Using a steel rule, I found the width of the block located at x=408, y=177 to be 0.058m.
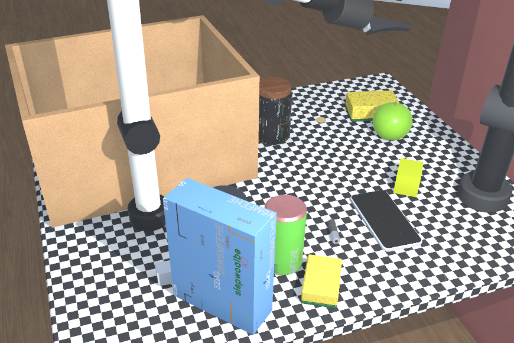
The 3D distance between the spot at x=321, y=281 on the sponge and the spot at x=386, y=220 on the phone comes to 0.29m.
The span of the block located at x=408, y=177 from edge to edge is 0.058m.
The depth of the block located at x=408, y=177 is 1.481m.
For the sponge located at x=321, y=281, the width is 0.073m.
